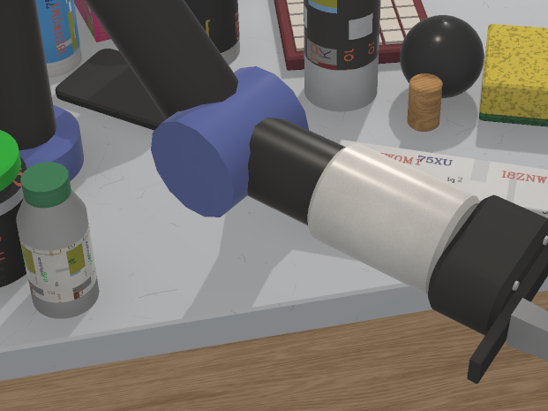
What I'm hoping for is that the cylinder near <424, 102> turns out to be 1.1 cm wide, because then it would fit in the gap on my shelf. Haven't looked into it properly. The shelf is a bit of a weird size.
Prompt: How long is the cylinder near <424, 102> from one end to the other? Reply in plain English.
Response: The true length of the cylinder near <424, 102>, not its pixel size, is 4.5 cm.

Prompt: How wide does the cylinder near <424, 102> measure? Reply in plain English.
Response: In reality, the cylinder near <424, 102> is 2.4 cm wide.

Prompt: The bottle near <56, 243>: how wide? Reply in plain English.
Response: The bottle near <56, 243> has a width of 4.4 cm.

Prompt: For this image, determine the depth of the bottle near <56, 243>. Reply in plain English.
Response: Seen from the camera, the bottle near <56, 243> lies at a depth of 73.6 cm.

